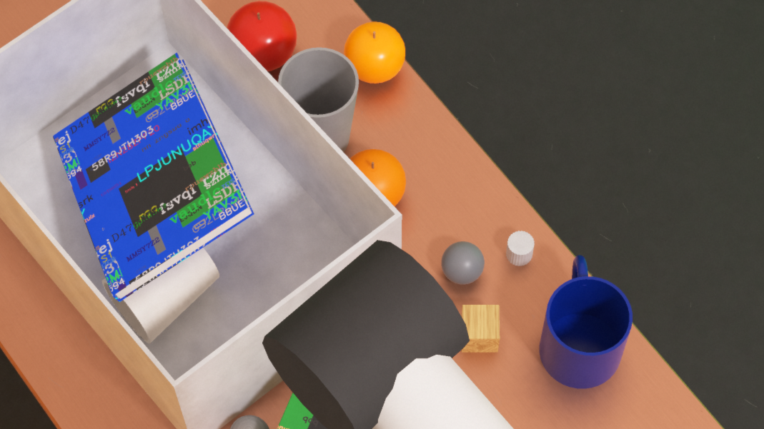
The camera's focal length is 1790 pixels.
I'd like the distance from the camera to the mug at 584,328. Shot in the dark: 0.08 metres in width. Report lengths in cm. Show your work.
Physical span ≈ 8.2 cm
Endpoints: (546, 311), (627, 338)
Span in pixels = √((627 - 546)² + (338 - 311)²) = 85 px
Depth = focal length · physical span / span in pixels = 1790 · 8.2 / 85 = 172.7 cm
